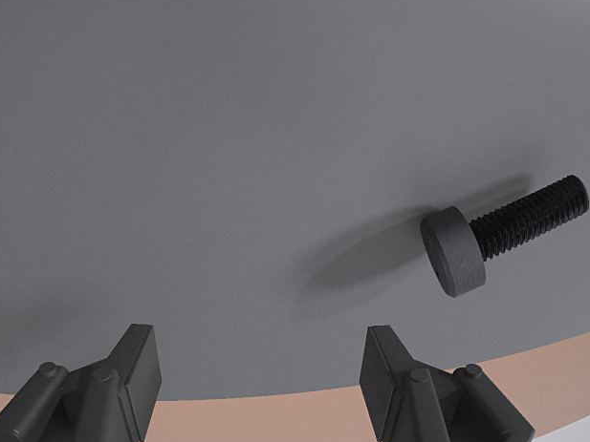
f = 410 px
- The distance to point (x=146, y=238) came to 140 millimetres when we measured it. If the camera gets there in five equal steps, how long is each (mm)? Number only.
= 28
